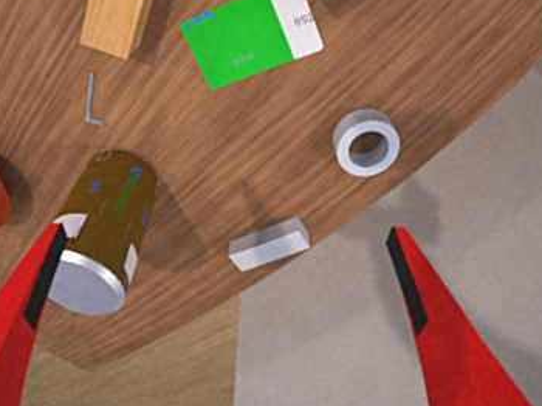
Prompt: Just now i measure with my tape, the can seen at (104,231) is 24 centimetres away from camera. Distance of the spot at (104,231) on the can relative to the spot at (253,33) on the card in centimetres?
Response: 16.4

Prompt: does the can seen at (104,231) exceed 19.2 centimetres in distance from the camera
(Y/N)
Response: Y

